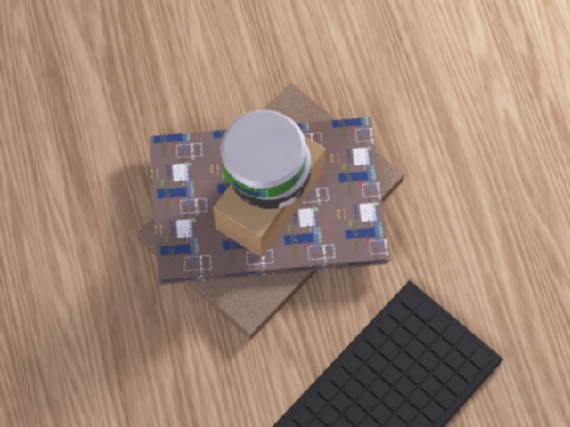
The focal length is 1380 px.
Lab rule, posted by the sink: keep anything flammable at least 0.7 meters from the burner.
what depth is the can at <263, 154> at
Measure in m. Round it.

1.4

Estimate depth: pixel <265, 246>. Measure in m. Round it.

1.5

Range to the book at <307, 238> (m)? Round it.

1.5

